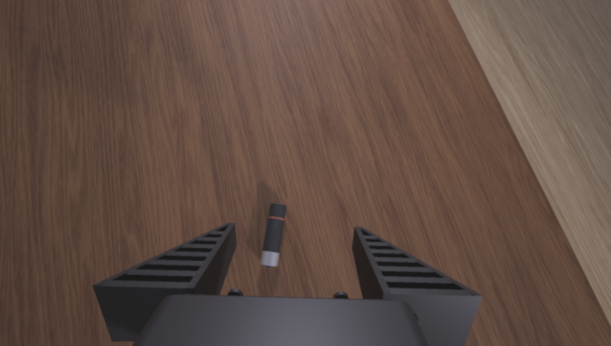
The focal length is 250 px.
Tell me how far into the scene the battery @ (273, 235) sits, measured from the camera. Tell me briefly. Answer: Roughly 20.3cm from the viewpoint.
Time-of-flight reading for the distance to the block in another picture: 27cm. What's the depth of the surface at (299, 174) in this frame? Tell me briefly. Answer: The depth is 23.7cm.
